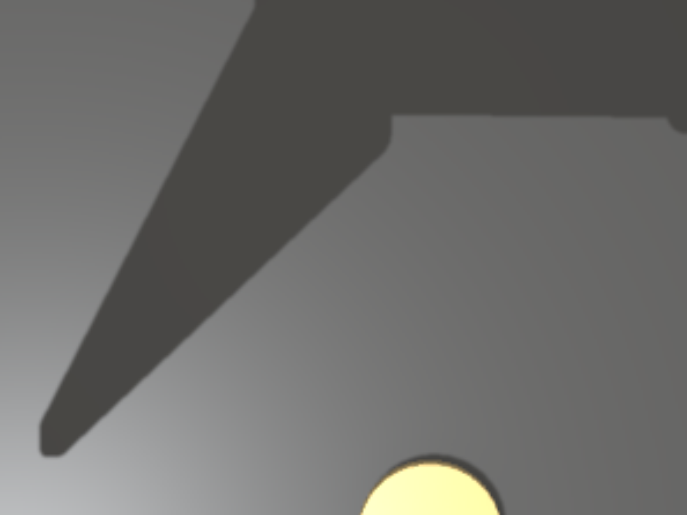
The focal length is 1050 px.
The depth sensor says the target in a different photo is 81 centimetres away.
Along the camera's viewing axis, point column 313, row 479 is 15 centimetres out.
